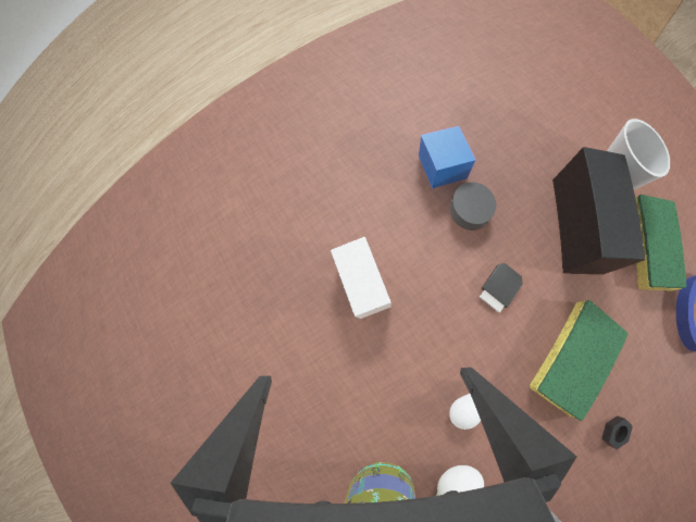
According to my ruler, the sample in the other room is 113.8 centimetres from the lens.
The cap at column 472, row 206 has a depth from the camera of 31 centimetres.
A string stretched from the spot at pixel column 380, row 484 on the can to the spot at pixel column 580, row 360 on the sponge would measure 22.2 centimetres.
